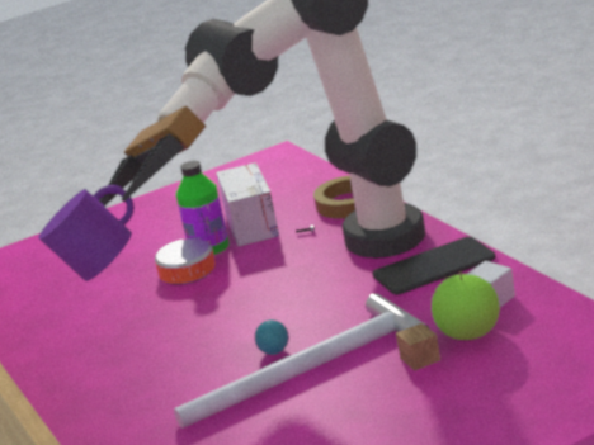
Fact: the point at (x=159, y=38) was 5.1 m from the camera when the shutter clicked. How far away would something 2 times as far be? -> That comes to 10.2 m.
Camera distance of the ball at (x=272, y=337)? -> That's 1.6 m.
